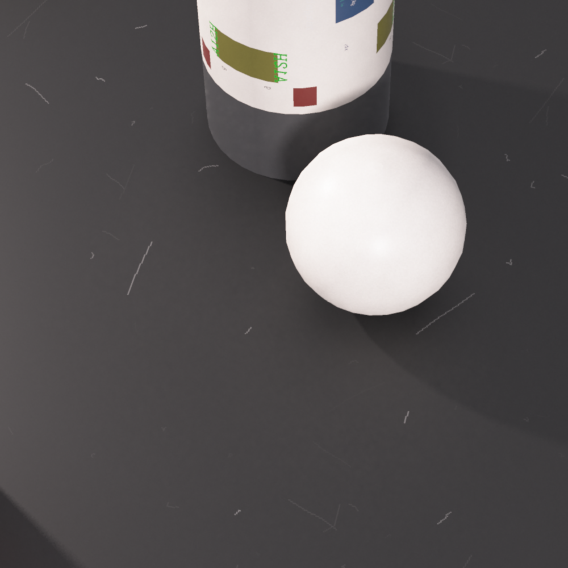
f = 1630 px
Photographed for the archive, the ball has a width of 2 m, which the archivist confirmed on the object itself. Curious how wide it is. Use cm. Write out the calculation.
2 m can't be right, so I'll go by the picture.
Distance ≈ 59.1 cm
Endpoints: (286, 227), (466, 221)
Apparent span = √((466 − 286)² + (227 − 221)²) = 180 px
Real span = distance × apparent span / focal length = 59.1 × 180 / 1630 = 6.5 cm
